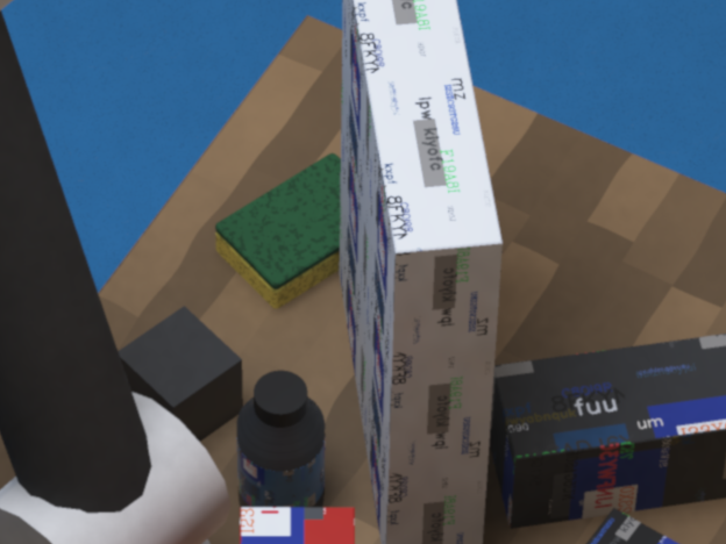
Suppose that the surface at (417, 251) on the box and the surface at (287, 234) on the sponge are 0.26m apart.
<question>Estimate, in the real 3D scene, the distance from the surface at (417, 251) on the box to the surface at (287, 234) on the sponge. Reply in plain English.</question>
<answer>Based on your figure, 0.26m.</answer>
